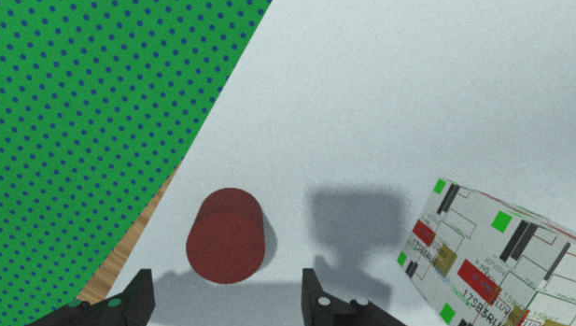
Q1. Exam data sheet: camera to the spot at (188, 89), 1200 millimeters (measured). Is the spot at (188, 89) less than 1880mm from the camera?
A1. Yes.

